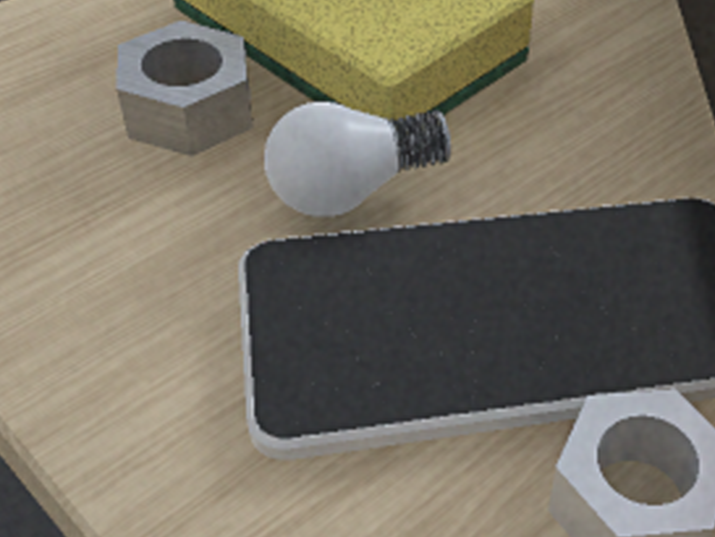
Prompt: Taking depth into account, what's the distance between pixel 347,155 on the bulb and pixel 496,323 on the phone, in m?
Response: 0.064 m

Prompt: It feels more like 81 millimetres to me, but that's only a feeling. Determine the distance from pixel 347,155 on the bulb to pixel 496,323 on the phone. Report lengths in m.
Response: 0.064 m

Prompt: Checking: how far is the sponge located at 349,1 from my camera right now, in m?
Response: 0.363 m

